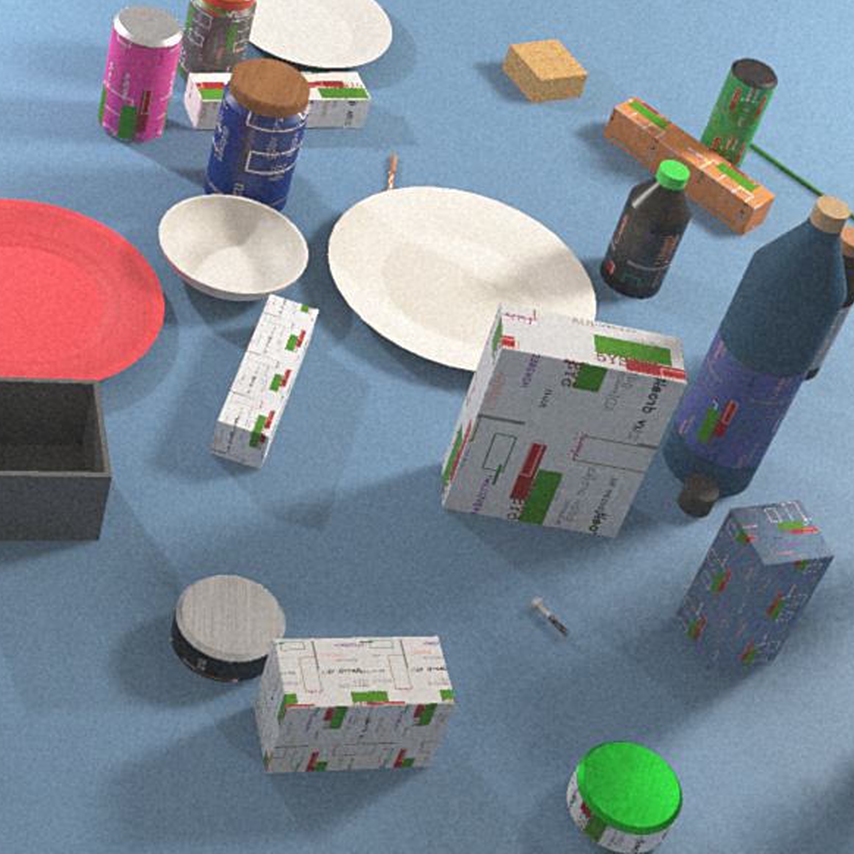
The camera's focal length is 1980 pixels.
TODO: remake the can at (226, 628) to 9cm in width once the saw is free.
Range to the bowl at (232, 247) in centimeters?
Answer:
188
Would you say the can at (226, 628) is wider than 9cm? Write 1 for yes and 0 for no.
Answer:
0
